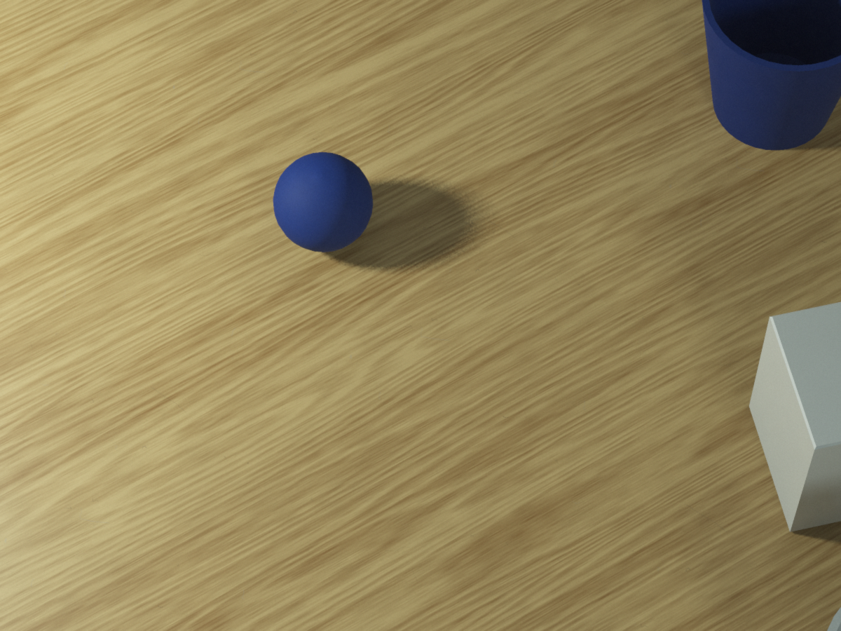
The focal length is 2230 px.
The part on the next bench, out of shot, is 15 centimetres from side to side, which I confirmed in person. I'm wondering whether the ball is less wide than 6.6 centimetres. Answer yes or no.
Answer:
Yes.
